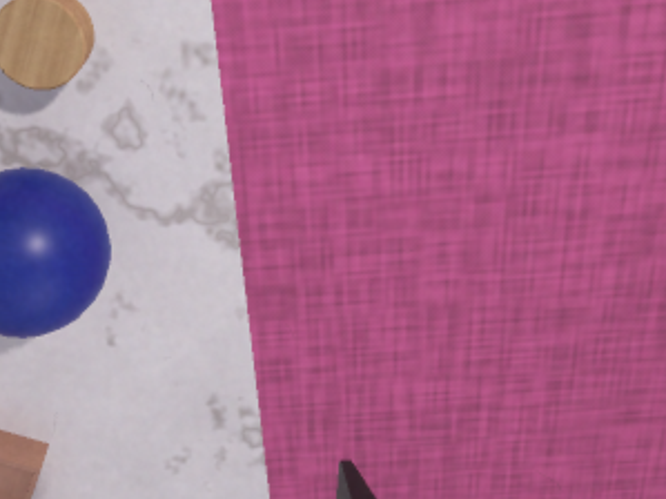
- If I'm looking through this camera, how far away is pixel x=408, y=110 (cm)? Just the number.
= 32
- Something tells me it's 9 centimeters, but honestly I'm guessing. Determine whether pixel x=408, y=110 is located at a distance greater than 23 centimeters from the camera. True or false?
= true
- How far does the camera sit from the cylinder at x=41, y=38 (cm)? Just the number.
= 26
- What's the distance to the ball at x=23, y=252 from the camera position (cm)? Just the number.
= 25
